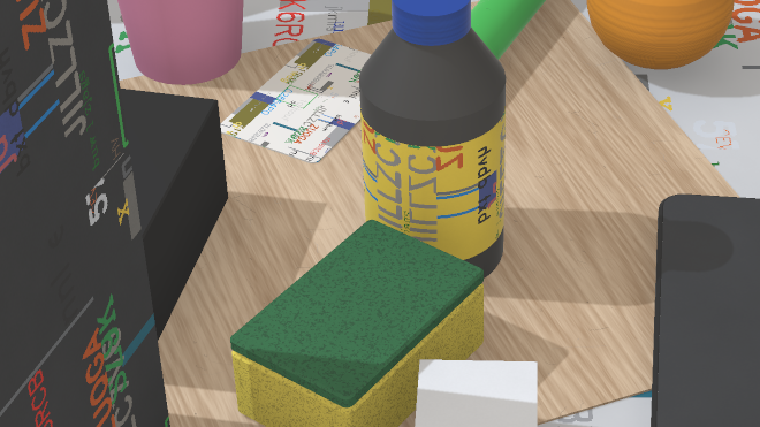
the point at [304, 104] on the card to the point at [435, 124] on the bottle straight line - 16.7 cm
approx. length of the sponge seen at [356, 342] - 9.3 cm
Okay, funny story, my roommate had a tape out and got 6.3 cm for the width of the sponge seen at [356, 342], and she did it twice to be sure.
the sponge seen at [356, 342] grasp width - 6.3 cm
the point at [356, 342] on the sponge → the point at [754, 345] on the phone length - 15.8 cm
